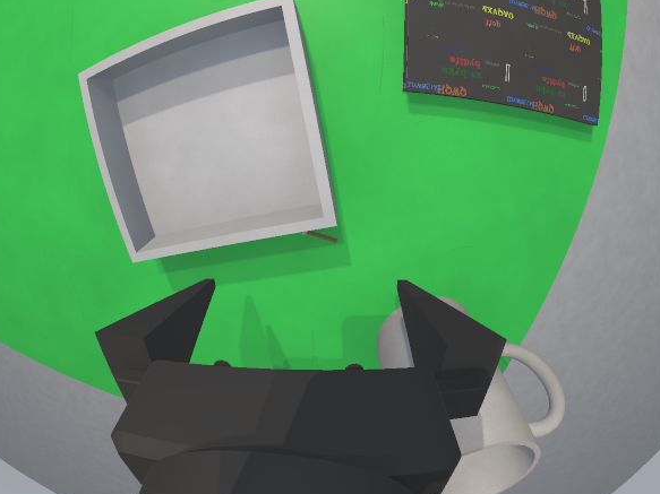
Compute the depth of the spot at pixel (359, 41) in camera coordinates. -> About 14.8 cm from the camera.
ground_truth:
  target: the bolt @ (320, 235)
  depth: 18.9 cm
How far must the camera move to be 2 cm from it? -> That comes to 16.9 cm.
